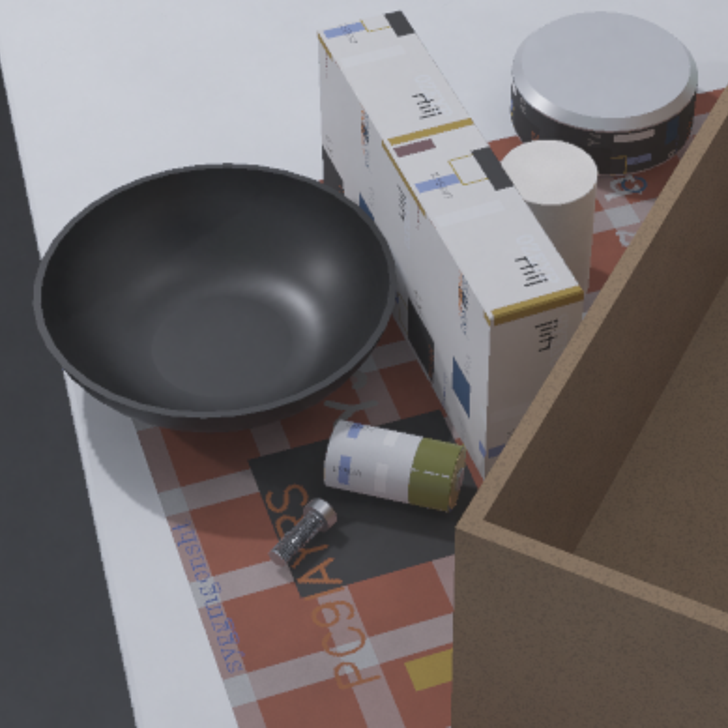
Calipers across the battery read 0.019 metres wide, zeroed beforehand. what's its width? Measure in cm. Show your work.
Real size ≈ 1.9 cm (given)
No estimate is needed, so the answer is 1.9 cm.
